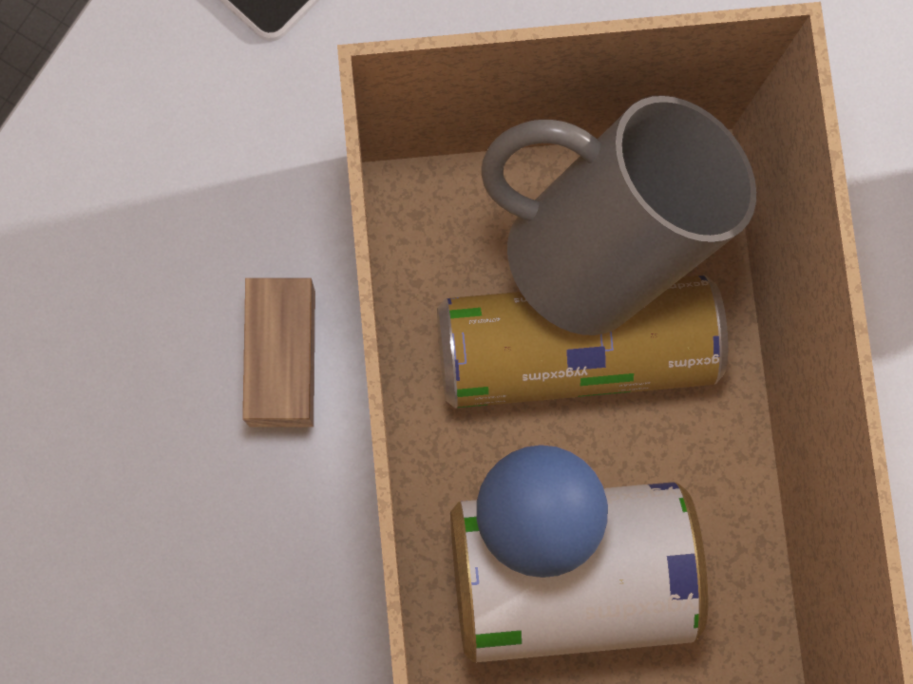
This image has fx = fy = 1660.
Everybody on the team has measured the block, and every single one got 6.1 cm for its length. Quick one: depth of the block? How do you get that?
Physical span = 6.1 cm (your figure)
Opposite edges: (278, 426), (279, 279)
Span in the image = sqrt((279 - 278)^2 + (426 - 279)^2) = 147 px
Depth = focal length * physical span / span in the image = 1660 * 6.1 / 147 = 68.9 cm
